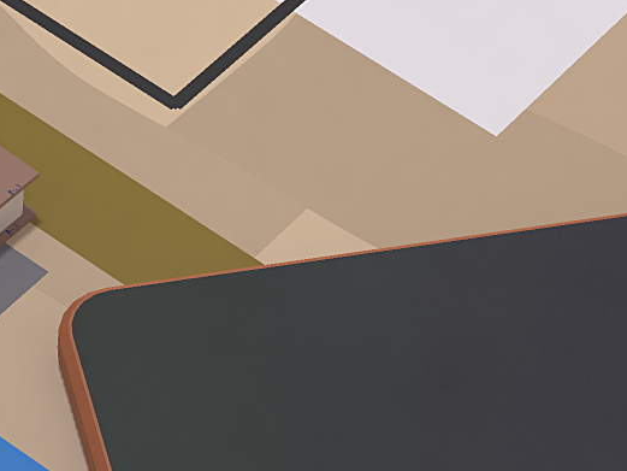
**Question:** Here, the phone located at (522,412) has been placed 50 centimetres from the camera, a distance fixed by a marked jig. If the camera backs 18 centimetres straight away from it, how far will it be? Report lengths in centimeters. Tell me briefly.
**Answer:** That comes to 68 centimetres.

